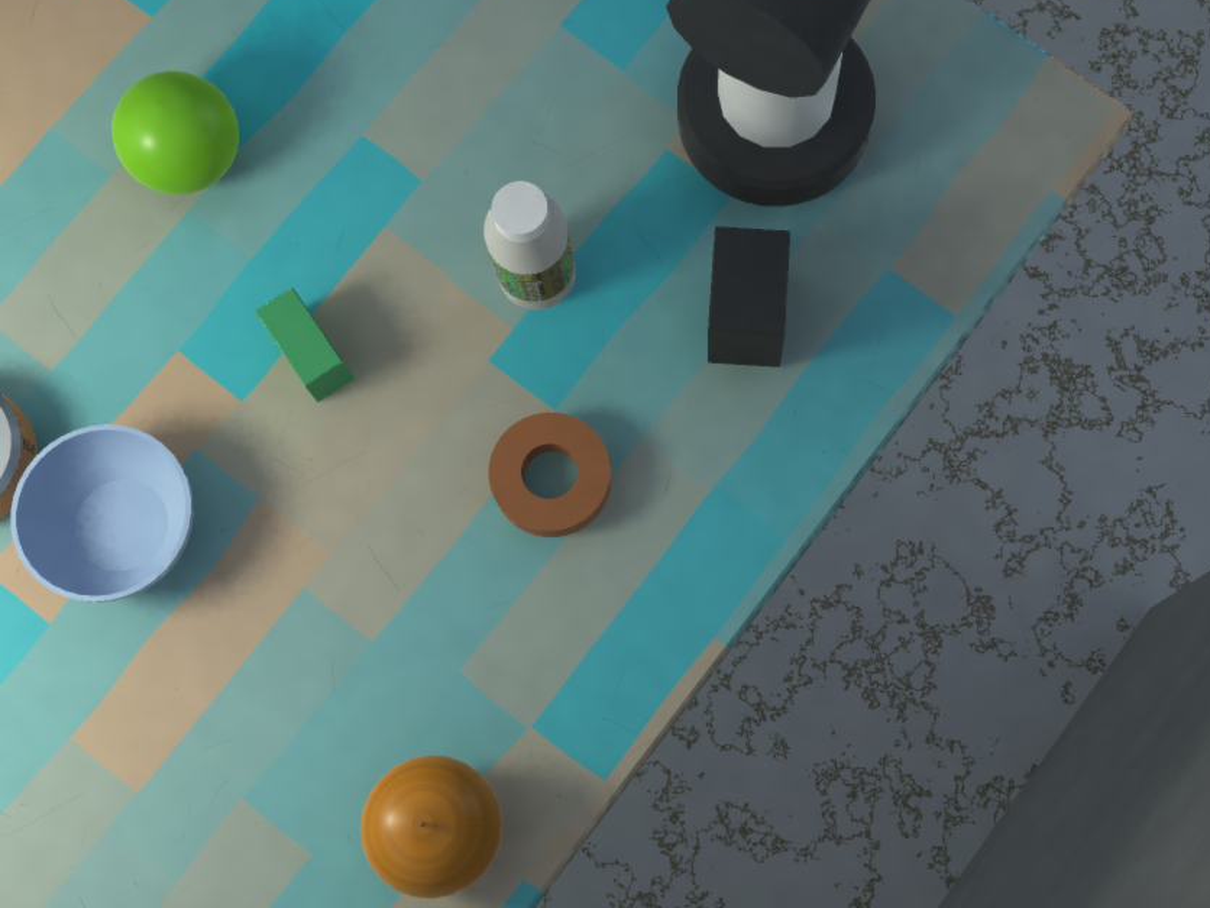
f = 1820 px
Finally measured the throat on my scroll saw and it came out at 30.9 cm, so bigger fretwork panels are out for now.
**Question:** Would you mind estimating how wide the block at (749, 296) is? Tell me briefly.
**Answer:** Somewhere near 4.1 cm.

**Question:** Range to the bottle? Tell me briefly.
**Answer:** Roughly 98.9 cm.

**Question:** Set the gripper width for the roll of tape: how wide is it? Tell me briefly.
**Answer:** roughly 6.8 cm

